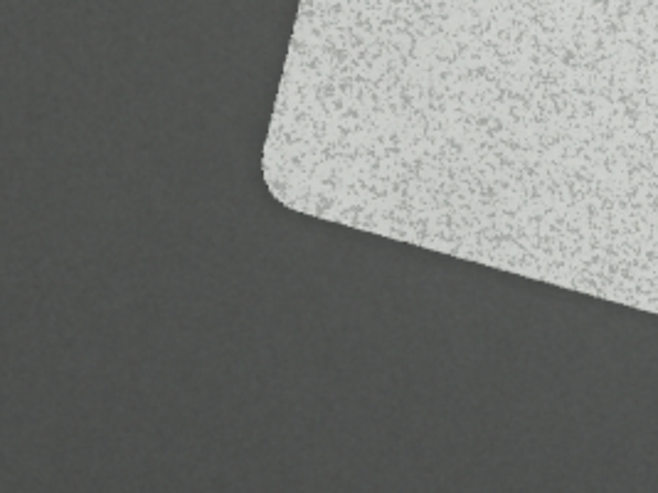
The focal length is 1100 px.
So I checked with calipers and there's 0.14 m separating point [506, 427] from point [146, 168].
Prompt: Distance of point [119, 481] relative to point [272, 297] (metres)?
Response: 0.072 m

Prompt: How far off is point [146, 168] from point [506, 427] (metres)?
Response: 0.14 m

